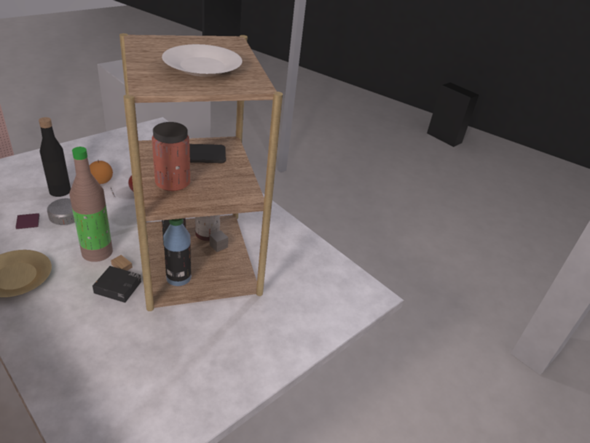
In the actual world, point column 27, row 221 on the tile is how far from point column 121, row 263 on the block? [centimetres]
~32.1 centimetres
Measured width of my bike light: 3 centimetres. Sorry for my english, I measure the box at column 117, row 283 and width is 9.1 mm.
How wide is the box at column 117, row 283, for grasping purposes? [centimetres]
I think there's been a mix-up: it looks like 9.1 centimetres, not 9.1 mm.
